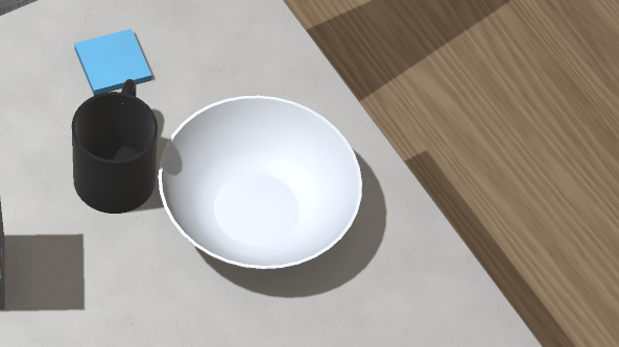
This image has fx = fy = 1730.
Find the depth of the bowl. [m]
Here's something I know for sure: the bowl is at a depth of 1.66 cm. Roughly 1.66 metres. The 1.66 cm figure must have the wrong number or unit.
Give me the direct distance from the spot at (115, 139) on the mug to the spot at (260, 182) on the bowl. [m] 0.14 metres
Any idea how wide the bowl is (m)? 0.19 metres
